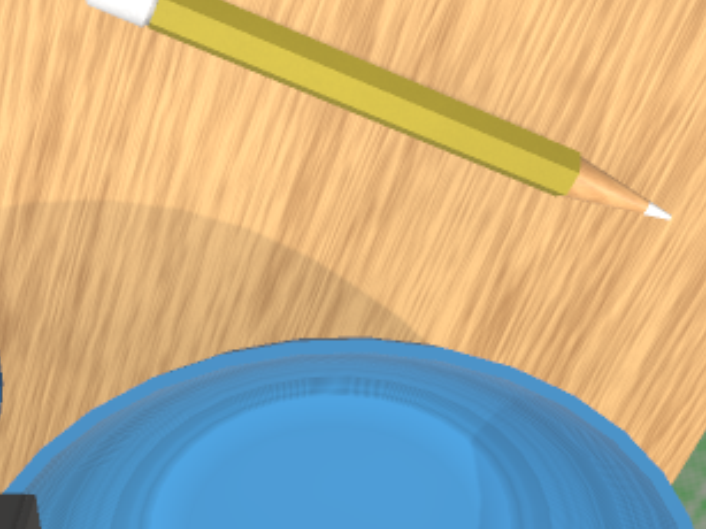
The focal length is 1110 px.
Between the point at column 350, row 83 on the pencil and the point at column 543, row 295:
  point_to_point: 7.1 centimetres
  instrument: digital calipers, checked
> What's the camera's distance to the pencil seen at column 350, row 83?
21.3 centimetres
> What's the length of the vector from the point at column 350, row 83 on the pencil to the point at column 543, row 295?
7.1 centimetres
